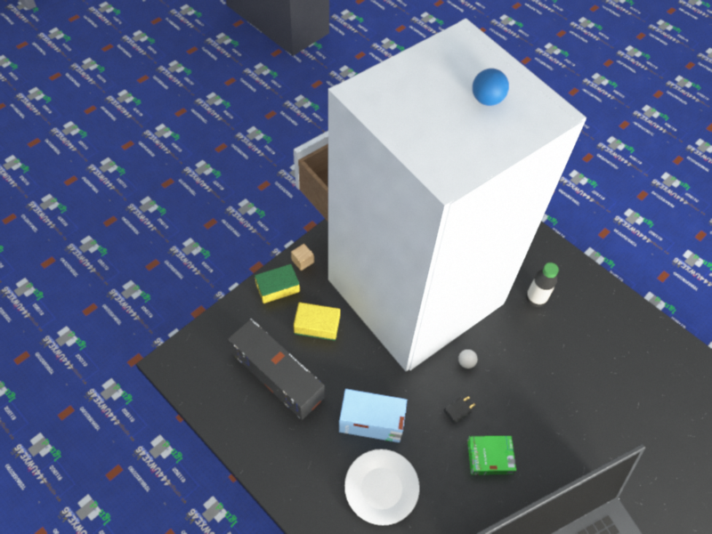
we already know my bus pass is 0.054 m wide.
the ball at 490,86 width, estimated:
0.053 m.
